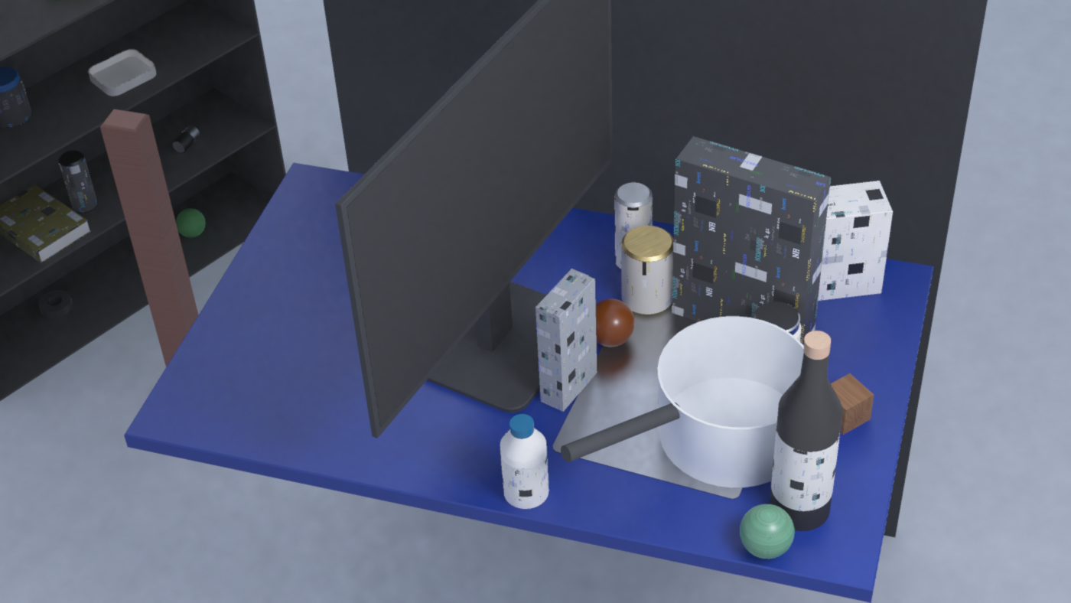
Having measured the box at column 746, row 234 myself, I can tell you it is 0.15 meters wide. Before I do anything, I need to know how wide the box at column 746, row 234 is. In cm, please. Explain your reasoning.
True size ≈ 15.0 cm (from the question)
So the width is 15.0 cm.
